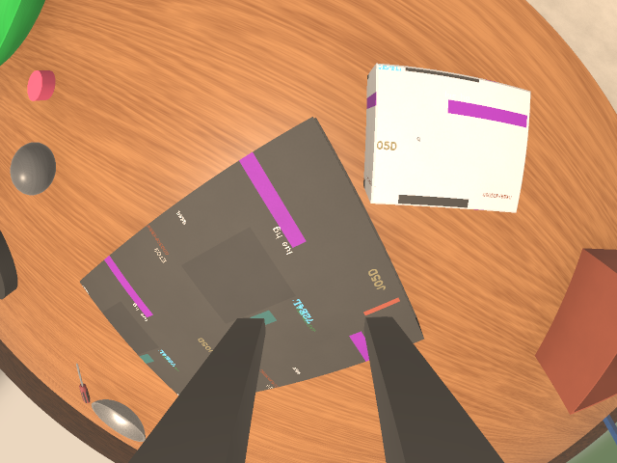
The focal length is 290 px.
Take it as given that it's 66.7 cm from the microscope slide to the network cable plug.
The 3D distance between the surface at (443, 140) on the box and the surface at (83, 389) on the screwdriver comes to 47 cm.
